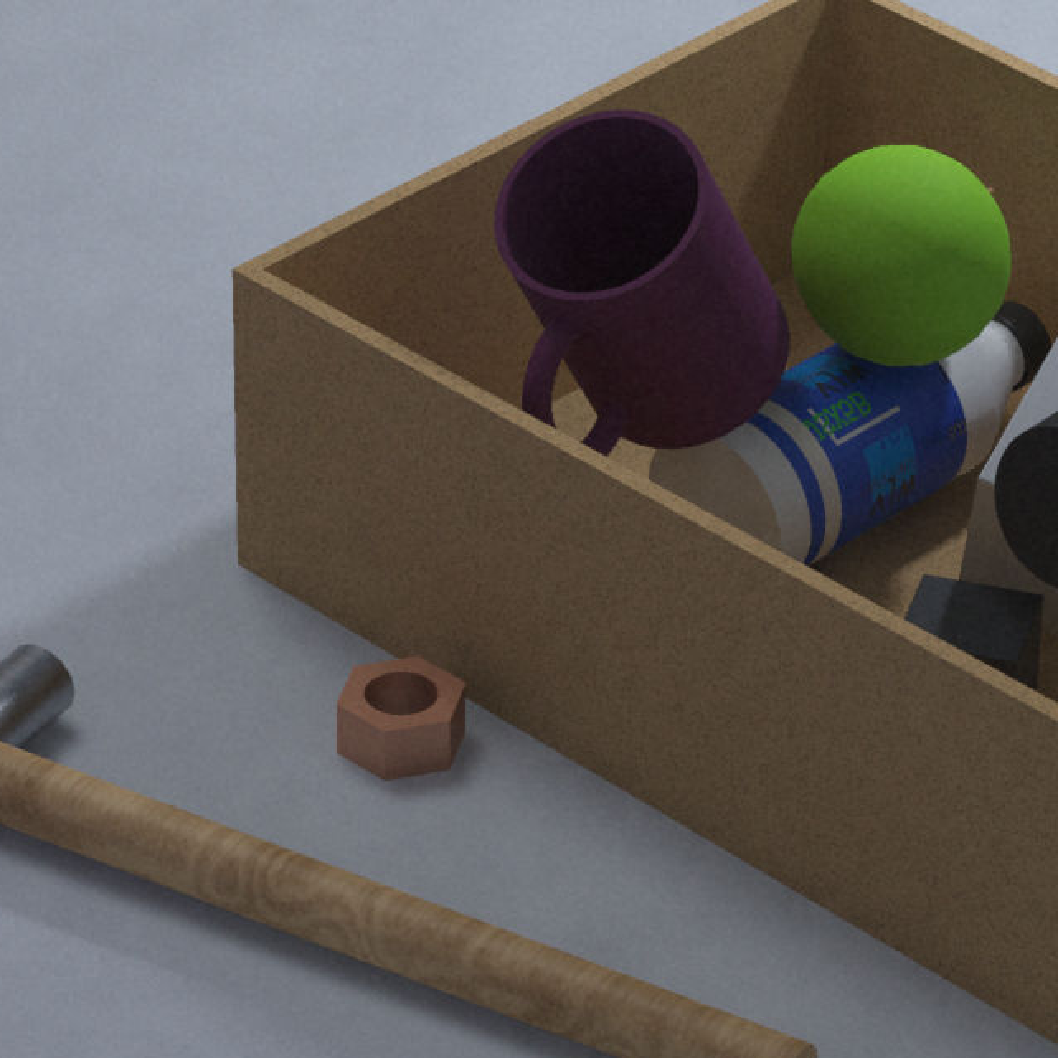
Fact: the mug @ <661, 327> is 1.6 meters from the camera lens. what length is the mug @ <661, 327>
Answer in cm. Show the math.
Distance ≈ 160.0 cm (given)
Edges: (614, 109), (668, 448)
Size in the image = √((668 − 614)² + (448 − 109)²) = 343 px
Focal length ≈ 6020 px
Physical size = distance × size in the image / focal length = 160.0 × 343 / 6020 = 9.1 cm
